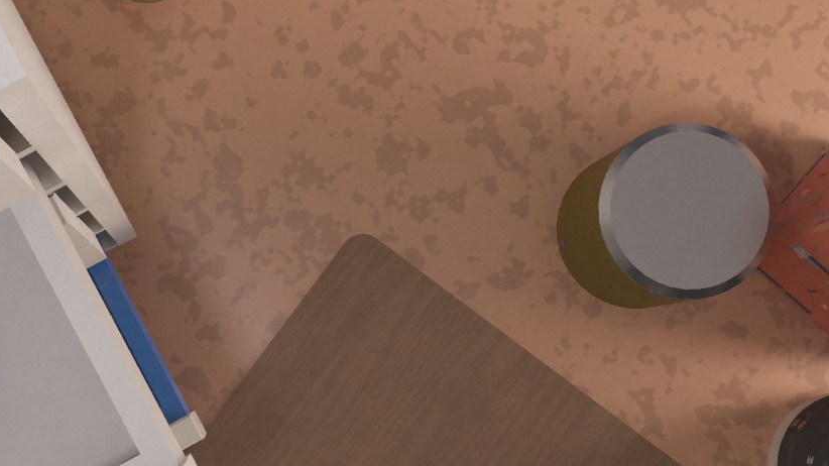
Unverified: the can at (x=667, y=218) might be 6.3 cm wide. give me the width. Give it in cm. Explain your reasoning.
Distance from the camera ≈ 77.0 cm
Opposite edges: (649, 130), (680, 301)
Size in the image = √((680 - 649)² + (301 - 130)²) = 174 px
Focal length ≈ 1850 px
Real size = distance from the camera × size in the image / focal length = 77.0 × 174 / 1850 = 7.2 cm
